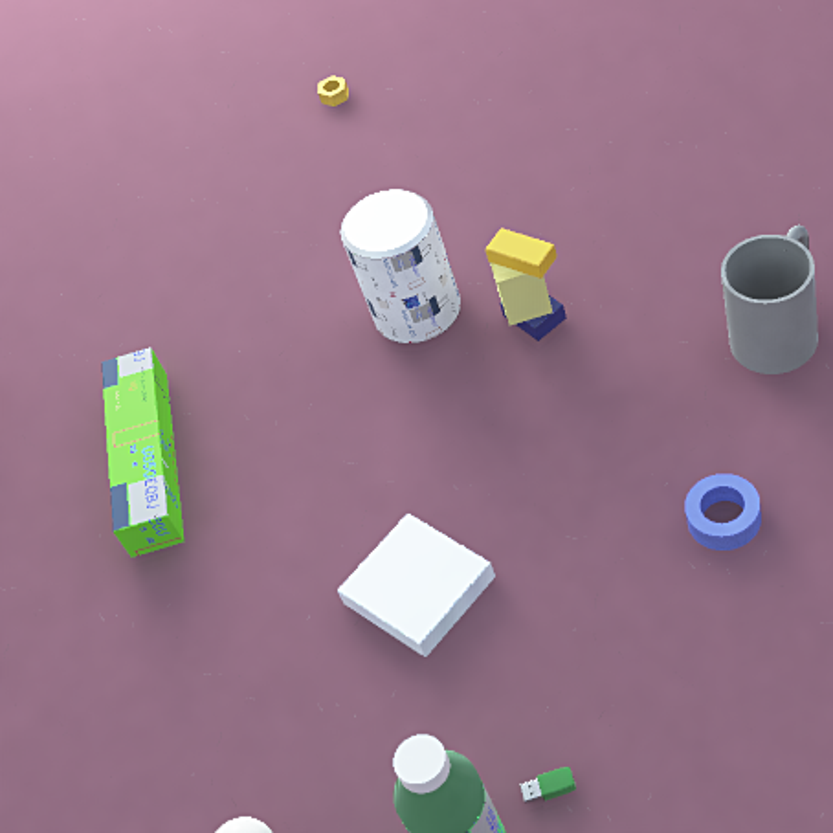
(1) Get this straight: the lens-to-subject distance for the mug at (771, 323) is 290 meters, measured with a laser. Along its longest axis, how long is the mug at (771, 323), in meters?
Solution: My estimate is 0.105 meters.
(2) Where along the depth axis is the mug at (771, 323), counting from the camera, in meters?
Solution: Roughly 1.146 meters. The 290 meters figure must have the wrong number or unit.
